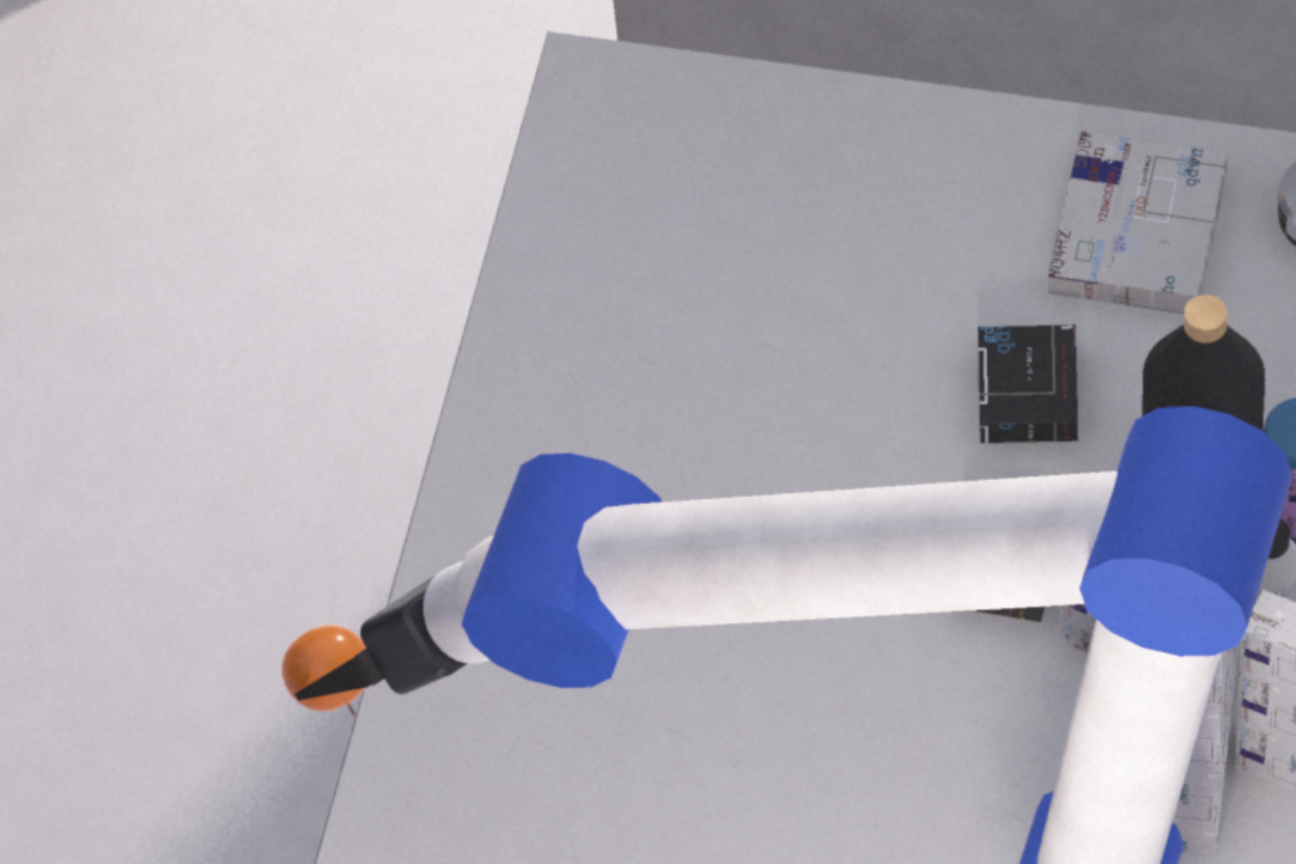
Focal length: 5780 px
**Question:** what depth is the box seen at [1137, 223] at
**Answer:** Roughly 14.6 feet.

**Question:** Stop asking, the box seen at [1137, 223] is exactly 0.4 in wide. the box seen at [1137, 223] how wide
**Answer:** 0.4 in can't be right. It looks like about 0.4 feet.

